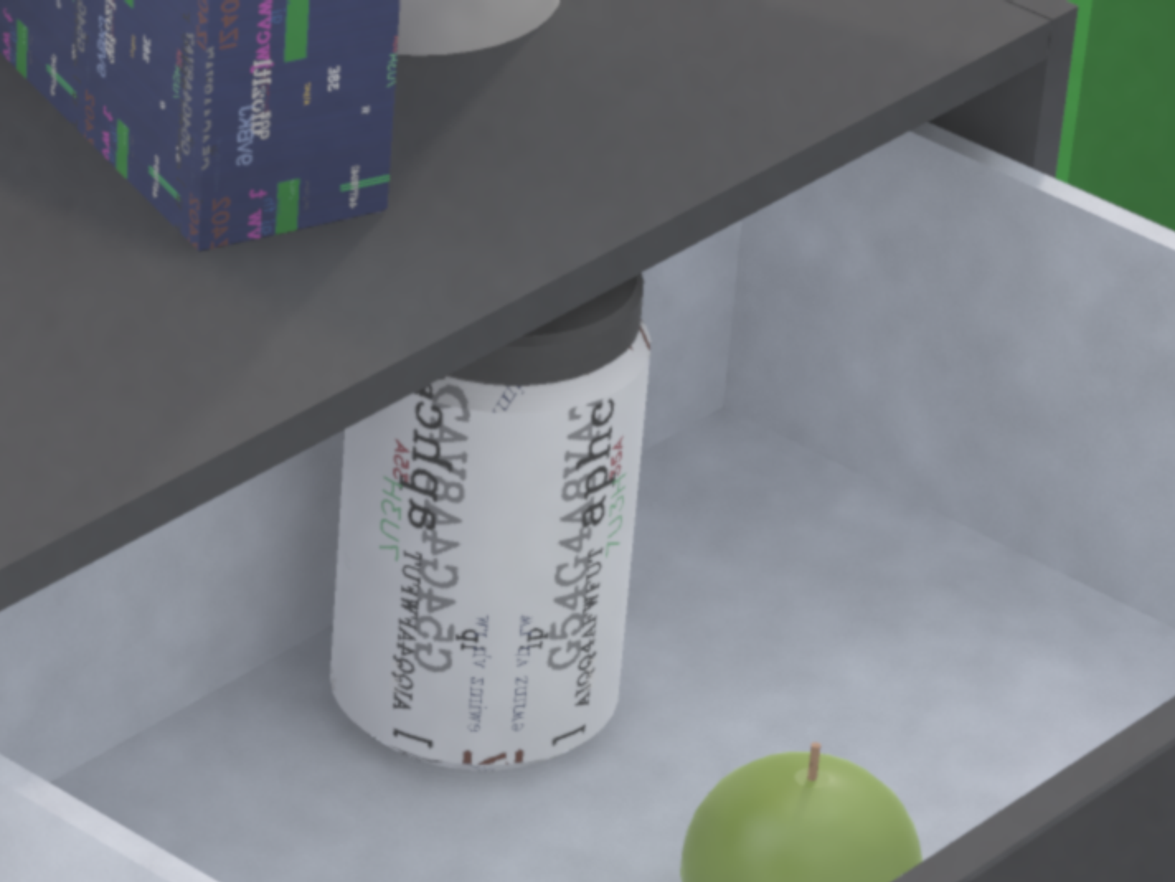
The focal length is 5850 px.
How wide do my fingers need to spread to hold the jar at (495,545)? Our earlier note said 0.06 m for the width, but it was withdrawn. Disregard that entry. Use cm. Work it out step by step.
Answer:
Distance ≈ 154.3 cm
Endpoints: (340, 502), (633, 528)
Apparent span = √((633 − 340)² + (528 − 502)²) = 294 px
True span = distance × apparent span ÷ focal length = 154.3 × 294 ÷ 5850 = 7.8 cm
